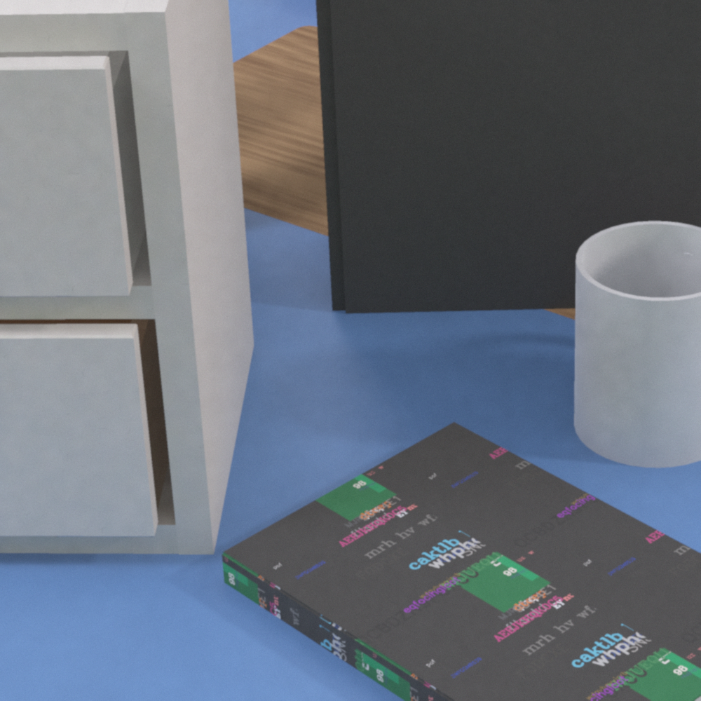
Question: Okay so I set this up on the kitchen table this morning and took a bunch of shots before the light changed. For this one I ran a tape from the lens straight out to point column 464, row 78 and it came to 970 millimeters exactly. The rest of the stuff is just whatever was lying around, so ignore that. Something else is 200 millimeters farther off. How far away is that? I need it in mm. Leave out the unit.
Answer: 1170

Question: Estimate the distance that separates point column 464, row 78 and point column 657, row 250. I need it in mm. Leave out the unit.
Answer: 112

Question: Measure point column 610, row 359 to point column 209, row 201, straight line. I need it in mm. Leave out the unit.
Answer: 170

